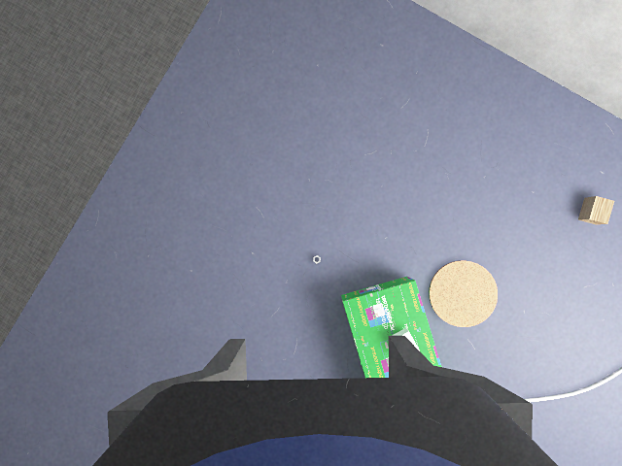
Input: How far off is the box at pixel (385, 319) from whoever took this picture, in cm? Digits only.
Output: 39.4
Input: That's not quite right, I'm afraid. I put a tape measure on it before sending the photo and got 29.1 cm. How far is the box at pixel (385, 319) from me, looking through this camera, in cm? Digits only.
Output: 29.1
